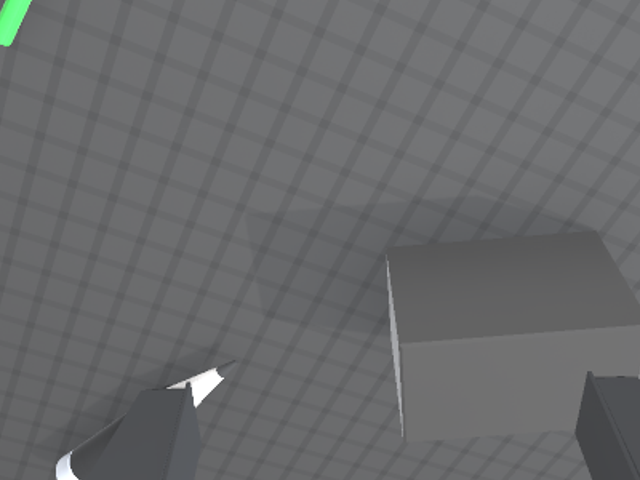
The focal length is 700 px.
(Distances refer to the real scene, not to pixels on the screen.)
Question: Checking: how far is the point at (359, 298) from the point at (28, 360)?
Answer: Roughly 14.4 centimetres.

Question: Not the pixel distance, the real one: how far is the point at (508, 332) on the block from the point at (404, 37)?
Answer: Roughly 10.2 centimetres.

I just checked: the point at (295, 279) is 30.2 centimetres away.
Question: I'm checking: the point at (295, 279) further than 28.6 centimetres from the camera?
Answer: Yep.

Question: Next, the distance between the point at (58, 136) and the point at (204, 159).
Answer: Roughly 5.4 centimetres.

